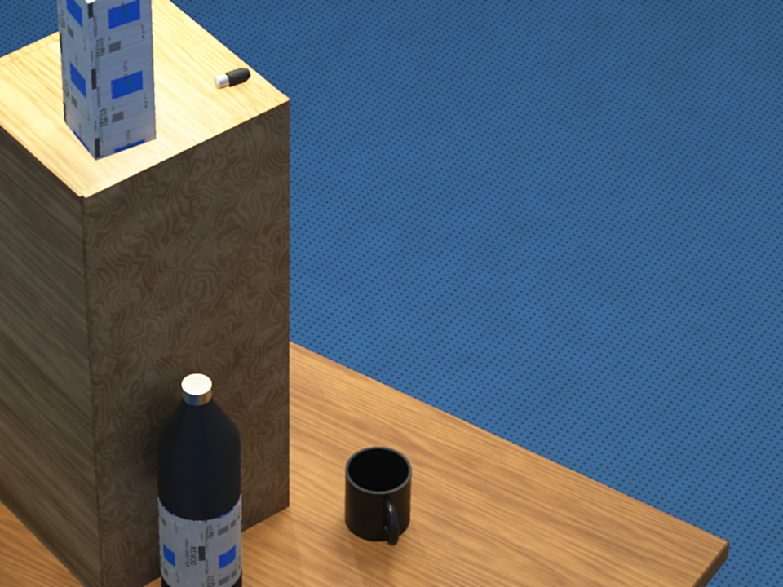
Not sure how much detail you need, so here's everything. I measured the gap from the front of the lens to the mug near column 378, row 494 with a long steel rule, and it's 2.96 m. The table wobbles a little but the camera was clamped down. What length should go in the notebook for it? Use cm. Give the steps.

Depth ≈ 296.0 cm (from the question)
Edges: (377, 541), (379, 446)
Apparent size = √((379 - 377)² + (541 - 446)²) = 95 px
Focal length ≈ 3380 px
Real size = depth × apparent size / focal length = 296.0 × 95 / 3380 = 8.3 cm
